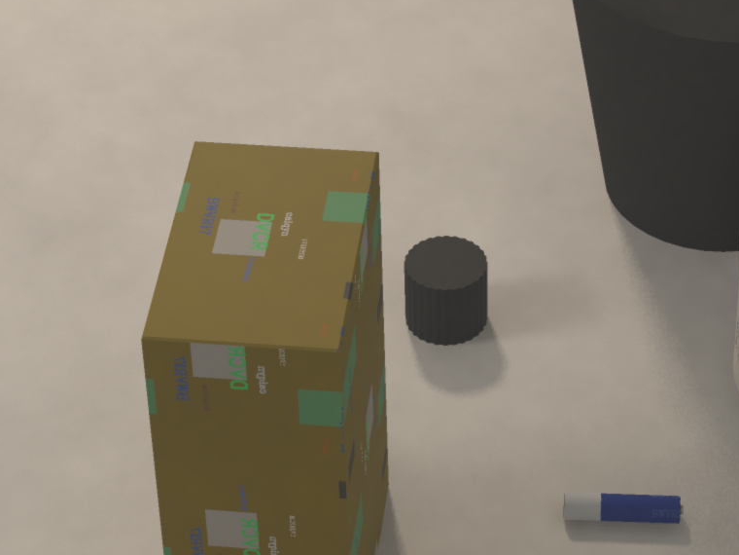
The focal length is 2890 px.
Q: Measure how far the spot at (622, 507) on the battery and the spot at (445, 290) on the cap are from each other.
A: 122 millimetres.
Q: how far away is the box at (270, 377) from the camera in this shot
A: 942 millimetres.
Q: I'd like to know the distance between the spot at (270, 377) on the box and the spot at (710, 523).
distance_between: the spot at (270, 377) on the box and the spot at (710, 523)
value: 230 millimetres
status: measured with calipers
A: 230 millimetres.
